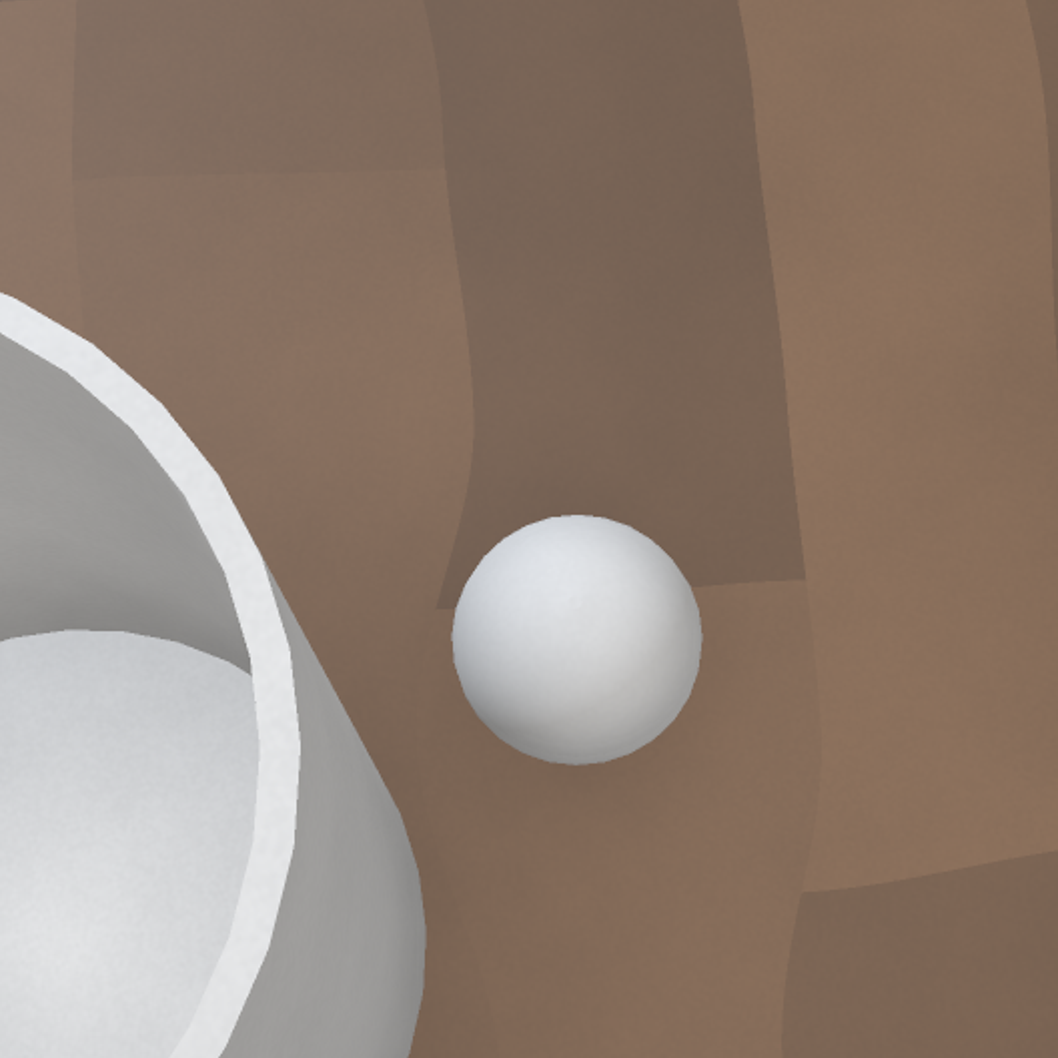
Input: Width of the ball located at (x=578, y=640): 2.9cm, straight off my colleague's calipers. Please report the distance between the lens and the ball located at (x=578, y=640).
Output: 21.8cm
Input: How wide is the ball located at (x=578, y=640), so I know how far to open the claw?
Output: 2.9cm
